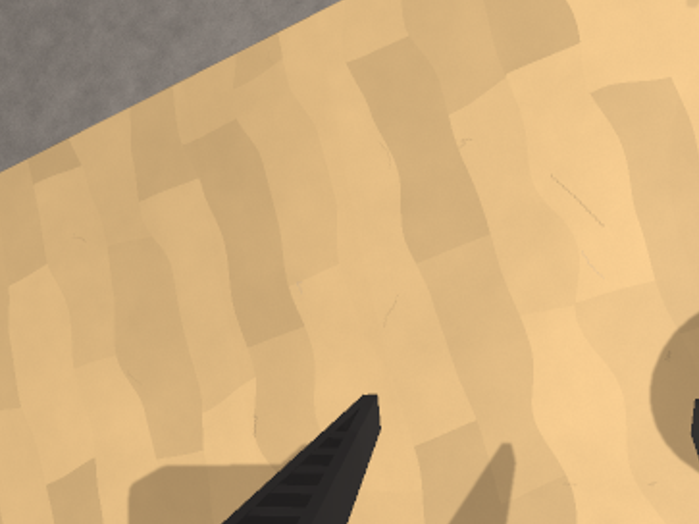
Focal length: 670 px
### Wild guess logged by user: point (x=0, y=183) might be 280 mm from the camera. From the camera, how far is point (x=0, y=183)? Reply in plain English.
Roughly 381 mm from the viewpoint.

